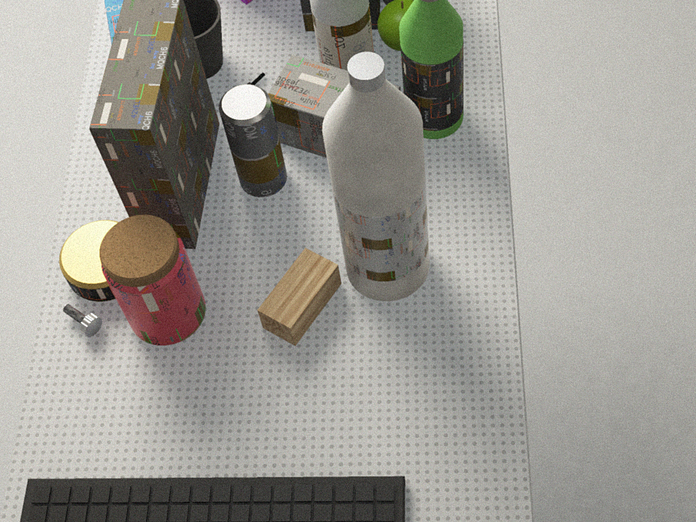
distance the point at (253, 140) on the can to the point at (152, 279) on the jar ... 19.3 centimetres.
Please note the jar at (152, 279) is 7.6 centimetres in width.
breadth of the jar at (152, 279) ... 7.6 centimetres.
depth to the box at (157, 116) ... 104.3 centimetres.
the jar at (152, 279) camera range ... 103.5 centimetres.
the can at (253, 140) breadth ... 5.1 centimetres.
